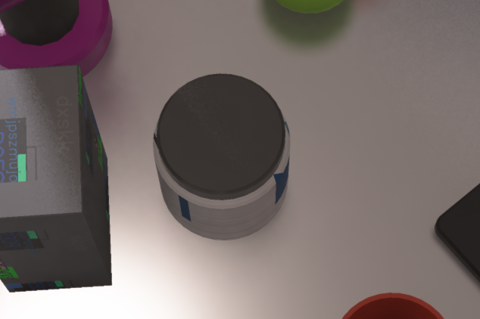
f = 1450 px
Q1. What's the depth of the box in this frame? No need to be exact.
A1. 80 cm

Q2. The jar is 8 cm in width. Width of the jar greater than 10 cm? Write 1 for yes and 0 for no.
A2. 0

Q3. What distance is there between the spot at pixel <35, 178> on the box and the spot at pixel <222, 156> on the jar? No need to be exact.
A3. 12 cm

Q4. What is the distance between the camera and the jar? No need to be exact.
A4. 84 cm

